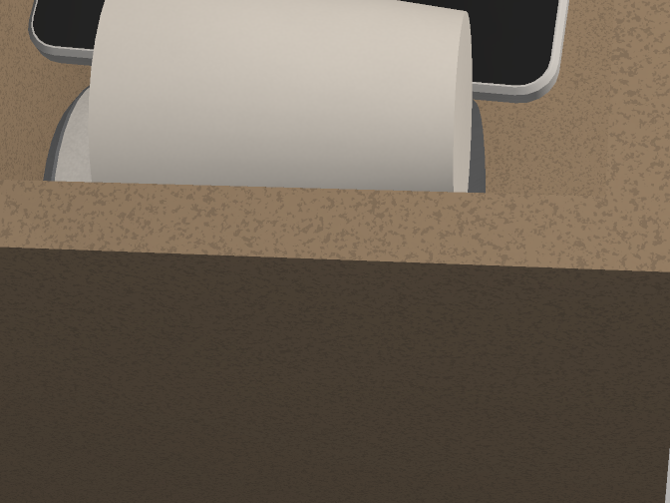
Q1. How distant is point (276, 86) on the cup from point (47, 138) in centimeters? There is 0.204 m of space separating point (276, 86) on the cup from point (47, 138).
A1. 20.4 cm

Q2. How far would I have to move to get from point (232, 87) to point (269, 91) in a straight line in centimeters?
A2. approx. 0.9 cm

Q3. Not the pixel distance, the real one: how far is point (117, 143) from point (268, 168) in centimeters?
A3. approx. 3.9 cm

